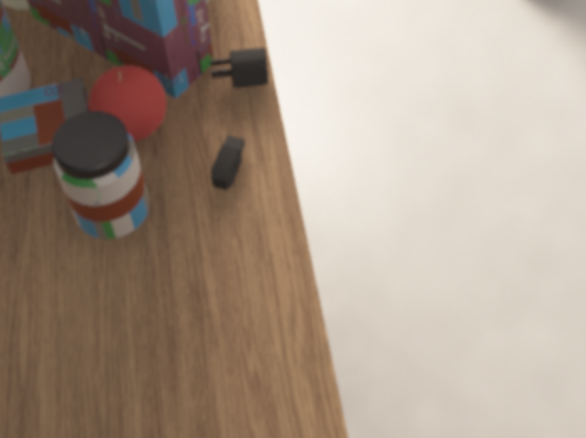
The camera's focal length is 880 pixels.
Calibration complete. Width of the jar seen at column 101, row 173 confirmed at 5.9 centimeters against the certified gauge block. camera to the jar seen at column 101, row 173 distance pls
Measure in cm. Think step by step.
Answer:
True span = 5.9 cm (your figure)
Edges: (63, 187), (137, 162)
Apparent span = √((137 - 63)² + (187 - 162)²) = 78 px
Distance = focal length · true span / apparent span = 880 · 5.9 / 78 = 66.6 cm
